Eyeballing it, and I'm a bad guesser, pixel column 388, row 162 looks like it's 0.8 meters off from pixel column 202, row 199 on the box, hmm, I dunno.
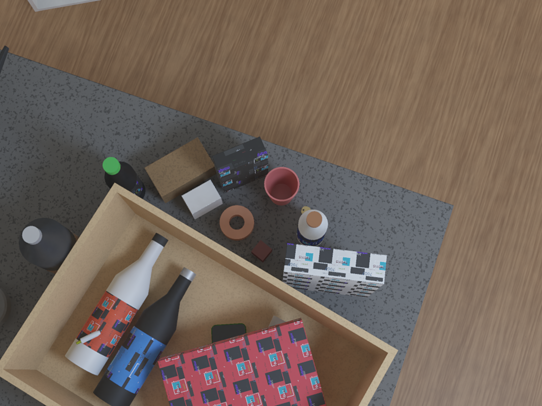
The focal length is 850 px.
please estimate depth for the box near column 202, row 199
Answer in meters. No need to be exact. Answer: Looks like 1.7 meters.
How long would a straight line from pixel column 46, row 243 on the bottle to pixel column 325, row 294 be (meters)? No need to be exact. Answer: It's about 0.6 meters.
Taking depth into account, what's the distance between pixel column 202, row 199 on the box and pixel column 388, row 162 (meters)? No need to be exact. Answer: That's roughly 1 meter.
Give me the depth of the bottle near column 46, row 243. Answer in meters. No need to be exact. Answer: Its depth is about 1.5 meters.
